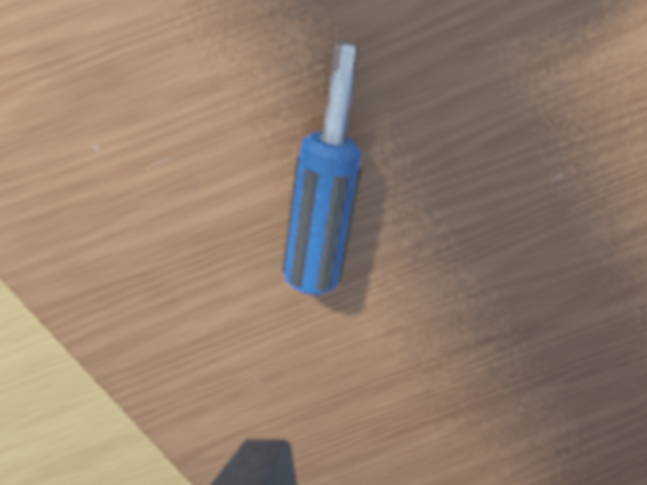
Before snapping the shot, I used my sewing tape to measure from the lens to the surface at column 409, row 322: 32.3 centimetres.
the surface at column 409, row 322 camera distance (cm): 32.3
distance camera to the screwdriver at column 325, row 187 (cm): 26
